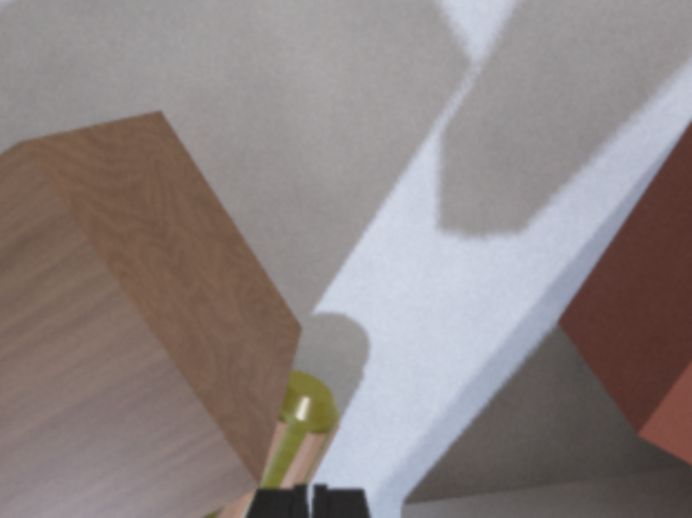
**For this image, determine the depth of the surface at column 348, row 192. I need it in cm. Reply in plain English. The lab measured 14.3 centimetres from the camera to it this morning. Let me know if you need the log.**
14.3 centimetres from the camera.

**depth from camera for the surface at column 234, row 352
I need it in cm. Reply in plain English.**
That's 11 centimetres.

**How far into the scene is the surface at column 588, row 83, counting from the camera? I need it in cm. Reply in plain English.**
That's 13.7 centimetres.

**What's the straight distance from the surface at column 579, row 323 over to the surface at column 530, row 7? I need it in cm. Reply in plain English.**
5.7 centimetres

